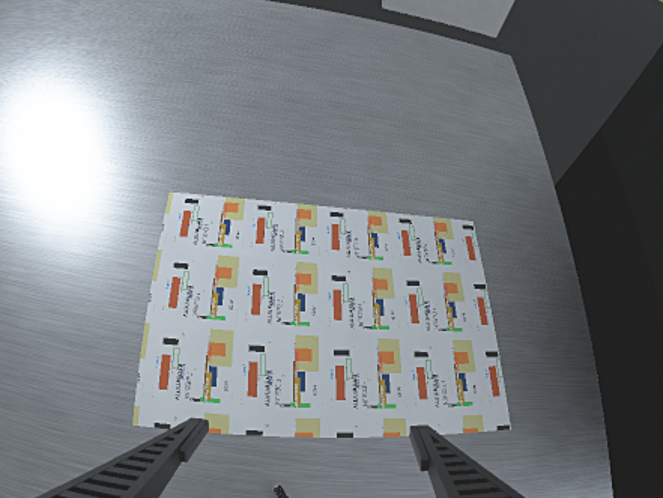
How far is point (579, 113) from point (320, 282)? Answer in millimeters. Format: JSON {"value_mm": 2346}
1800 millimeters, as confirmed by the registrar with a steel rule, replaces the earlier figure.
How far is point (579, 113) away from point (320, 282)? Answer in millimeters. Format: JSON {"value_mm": 1800}
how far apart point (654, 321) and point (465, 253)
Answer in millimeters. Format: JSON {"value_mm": 308}
